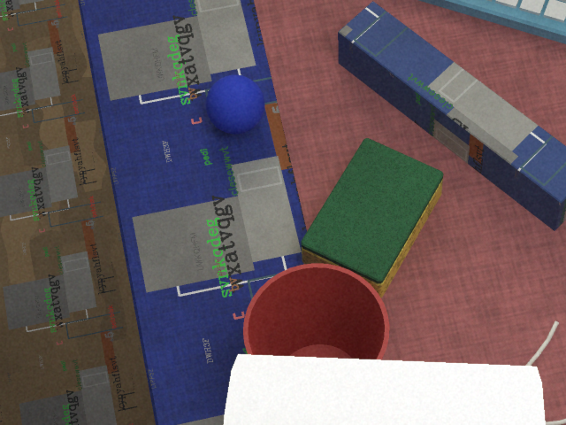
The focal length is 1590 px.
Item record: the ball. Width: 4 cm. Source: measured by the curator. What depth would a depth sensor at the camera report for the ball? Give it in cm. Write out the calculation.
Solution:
Real size = 4.0 cm (given)
Edges: (206, 104), (263, 104)
Size in the image = 263 - 206 = 57 px
Distance from the camera = focal length * real size / size in the image = 1590 * 4.0 / 57 = 111.6 cm
